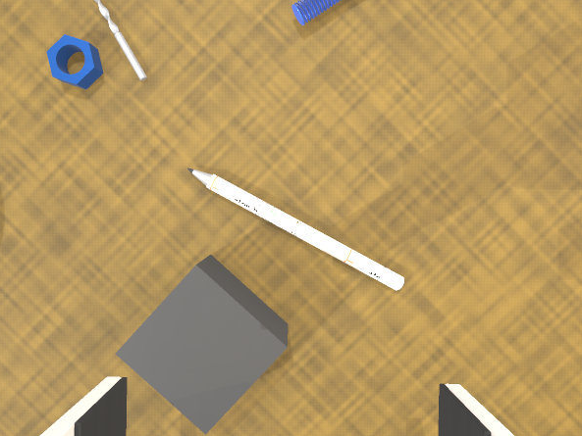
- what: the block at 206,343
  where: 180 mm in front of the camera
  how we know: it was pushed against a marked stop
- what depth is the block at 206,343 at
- The stated value is 180 mm.
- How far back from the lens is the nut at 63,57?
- It's 203 mm away.
